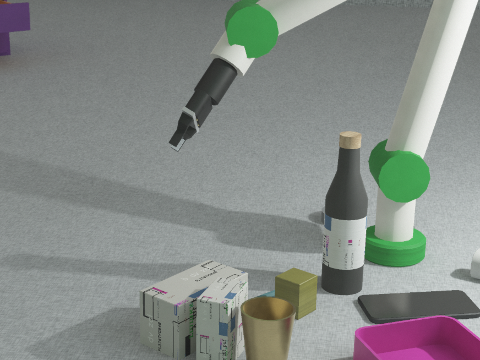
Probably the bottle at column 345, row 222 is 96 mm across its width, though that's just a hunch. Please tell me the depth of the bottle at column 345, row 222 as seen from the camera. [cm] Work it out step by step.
Real size ~ 5.8 cm
Opposite edges: (325, 212), (367, 214)
Size in pixels = sqrt((367 - 325)**2 + (214 - 212)**2) = 42 px
Focal length ~ 940 px
Depth = focal length * real size / size in pixels = 940 * 5.8 / 42 = 129.8 cm
